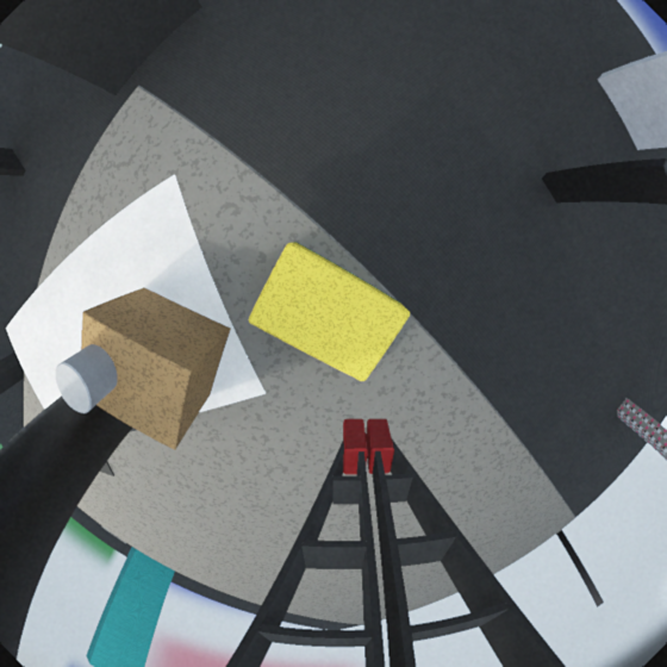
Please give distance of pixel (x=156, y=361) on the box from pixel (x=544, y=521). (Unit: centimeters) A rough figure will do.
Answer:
Approximately 73 cm
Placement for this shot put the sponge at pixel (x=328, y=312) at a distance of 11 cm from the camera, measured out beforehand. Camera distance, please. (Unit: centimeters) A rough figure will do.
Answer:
11 cm
